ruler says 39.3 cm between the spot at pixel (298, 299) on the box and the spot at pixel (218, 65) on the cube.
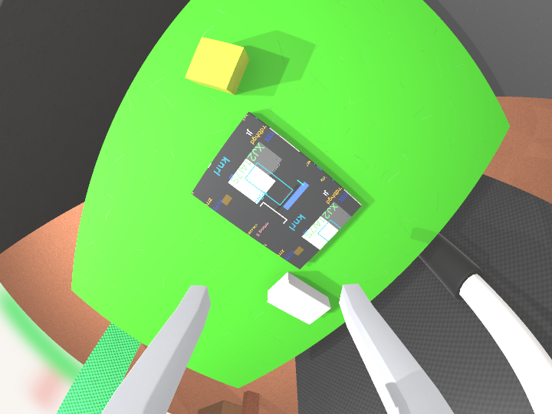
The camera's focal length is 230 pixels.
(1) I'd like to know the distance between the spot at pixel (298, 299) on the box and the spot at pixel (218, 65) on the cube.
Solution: 39.3 cm
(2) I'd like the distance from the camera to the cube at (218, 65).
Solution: 24 cm
